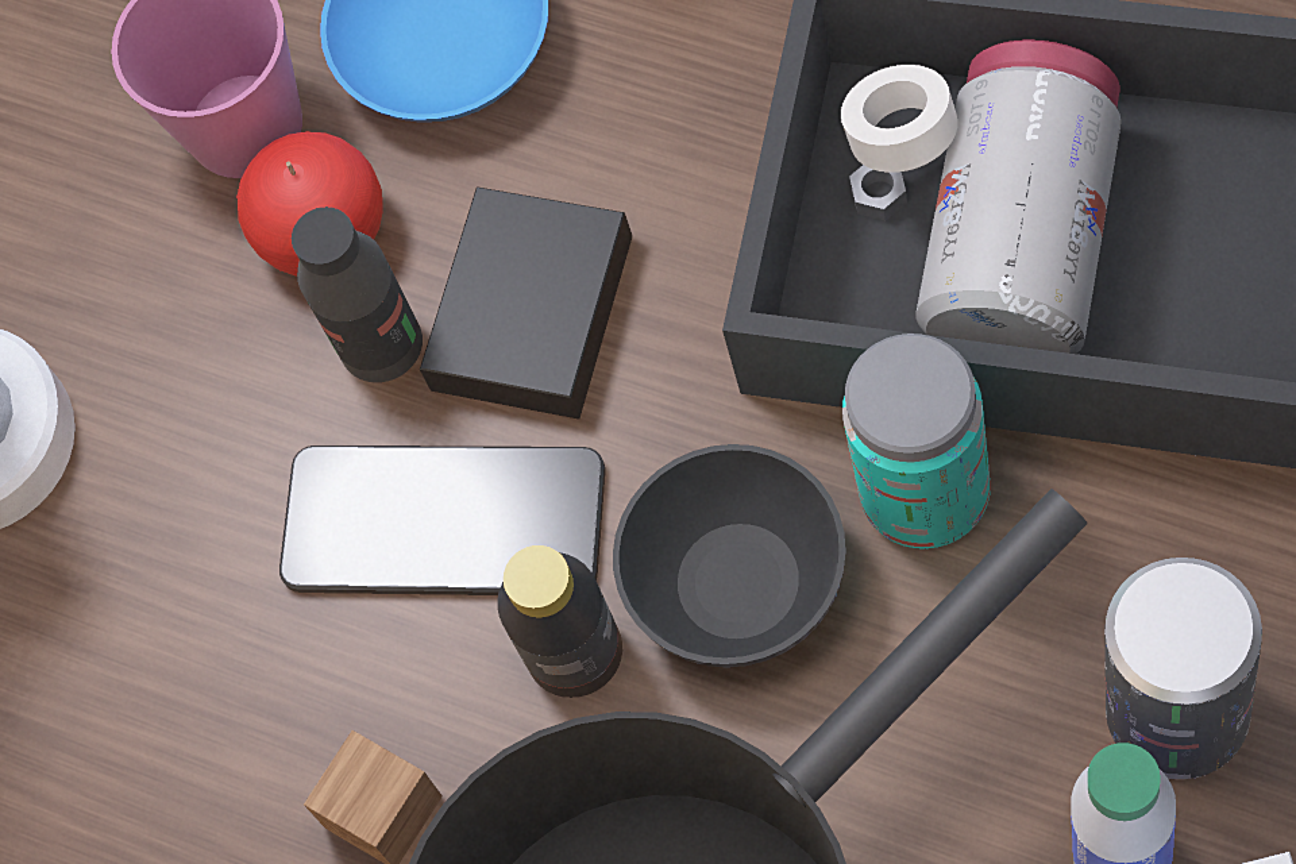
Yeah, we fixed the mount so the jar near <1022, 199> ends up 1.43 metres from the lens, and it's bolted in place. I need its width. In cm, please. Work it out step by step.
Distance from the camera = 143.0 cm (your figure)
Edges: (941, 180), (1106, 208)
Size in the image = sqrt((1106 - 941)^2 + (208 - 180)^2) = 167 px
Focal length ≈ 2980 px
Real size = distance from the camera * size in the image / focal length = 143.0 * 167 / 2980 = 8.0 cm
